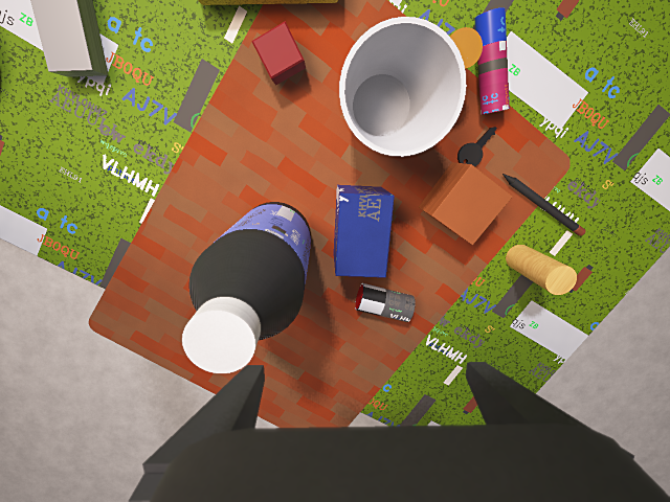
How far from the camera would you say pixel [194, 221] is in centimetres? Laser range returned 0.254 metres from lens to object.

25.4 centimetres

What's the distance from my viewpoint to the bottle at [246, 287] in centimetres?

13.5 centimetres

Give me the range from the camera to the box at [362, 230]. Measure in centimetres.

20.9 centimetres

